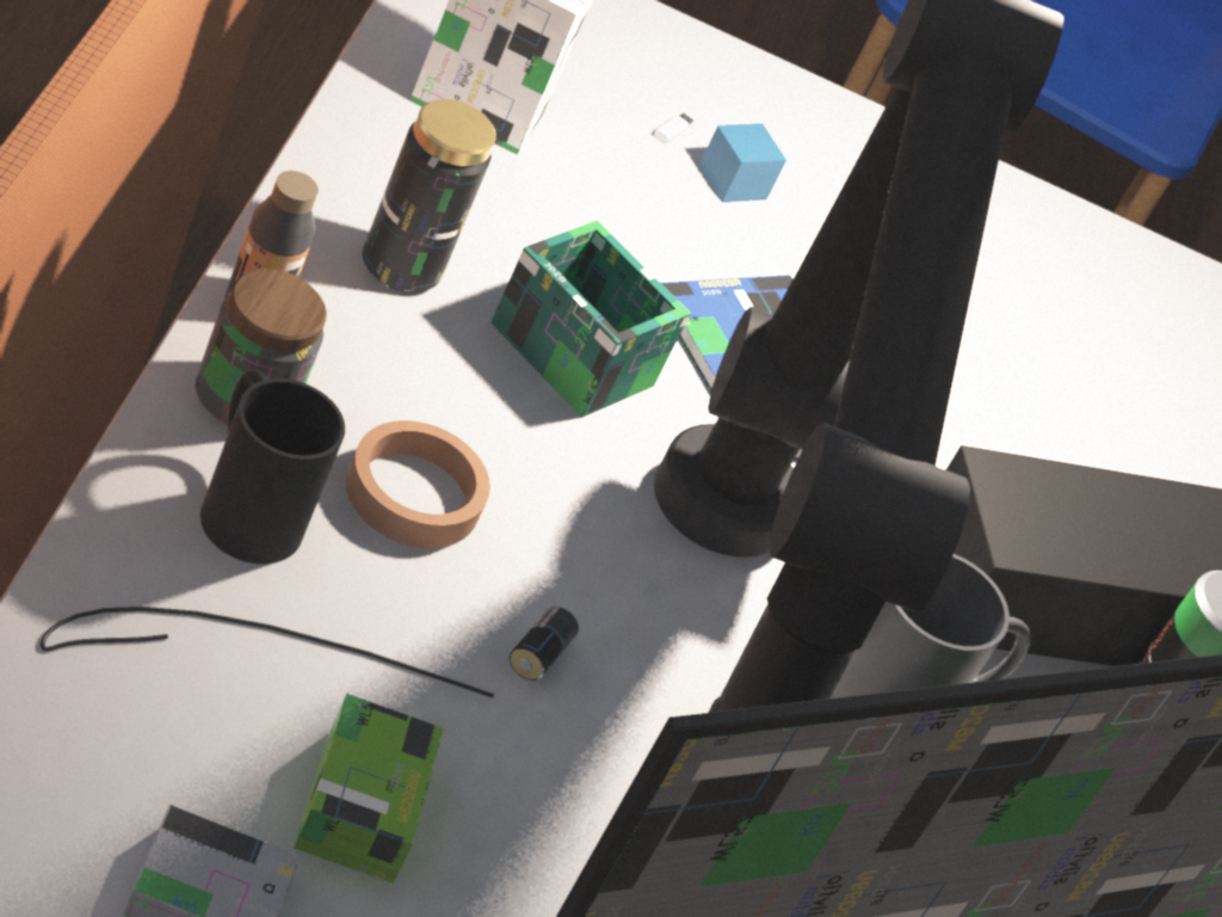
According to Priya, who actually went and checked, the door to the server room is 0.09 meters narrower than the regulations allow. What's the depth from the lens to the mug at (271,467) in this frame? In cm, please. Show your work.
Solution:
Real span ≈ 12.2 cm
Opposite edges: (247, 561), (297, 381)
Span in the image = √((297 - 247)² + (561 - 381)²) = 187 px
Focal length ≈ 2950 px
Distance from the camera = focal length · real span / span in the image = 2950 · 12.2 / 187 = 192.5 cm
